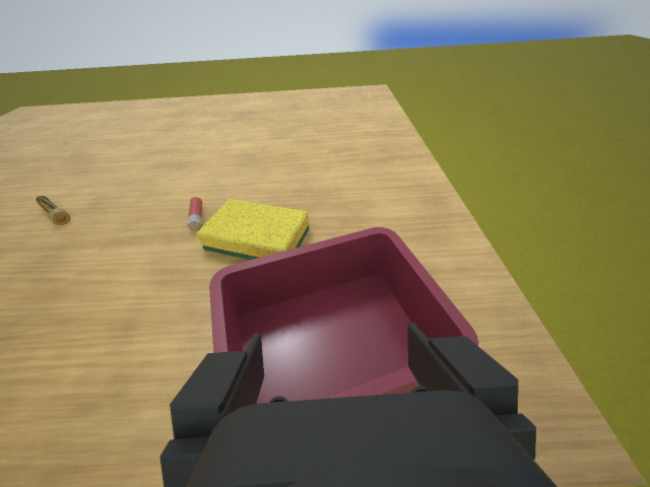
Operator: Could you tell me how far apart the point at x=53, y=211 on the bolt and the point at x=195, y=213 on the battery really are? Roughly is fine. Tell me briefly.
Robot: I get 0.17 m.
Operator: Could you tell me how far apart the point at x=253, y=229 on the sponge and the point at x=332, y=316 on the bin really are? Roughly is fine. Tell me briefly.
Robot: It's about 0.12 m.
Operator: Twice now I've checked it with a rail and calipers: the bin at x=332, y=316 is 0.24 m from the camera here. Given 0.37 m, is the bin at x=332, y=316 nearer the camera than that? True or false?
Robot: true
